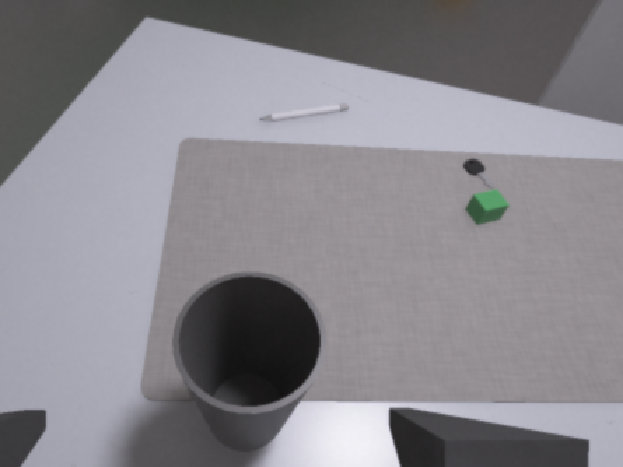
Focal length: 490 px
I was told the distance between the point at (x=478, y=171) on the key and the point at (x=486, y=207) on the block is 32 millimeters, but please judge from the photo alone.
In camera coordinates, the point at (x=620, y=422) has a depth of 365 millimeters.
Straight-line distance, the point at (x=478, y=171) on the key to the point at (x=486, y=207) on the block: 68 millimeters.
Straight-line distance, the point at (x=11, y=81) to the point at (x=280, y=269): 1726 millimeters.
